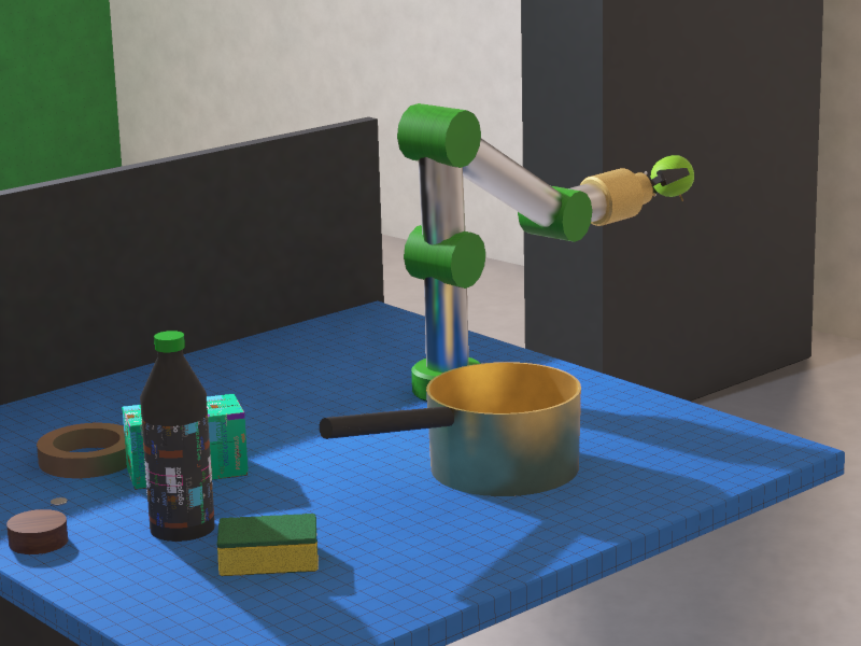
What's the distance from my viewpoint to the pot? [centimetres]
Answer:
210 cm.
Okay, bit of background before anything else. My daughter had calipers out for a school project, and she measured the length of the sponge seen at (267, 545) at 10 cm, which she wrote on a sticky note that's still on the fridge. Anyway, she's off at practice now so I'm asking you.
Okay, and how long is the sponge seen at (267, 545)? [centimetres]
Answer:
10 cm.
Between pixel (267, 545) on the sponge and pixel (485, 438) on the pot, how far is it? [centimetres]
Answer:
30 cm.
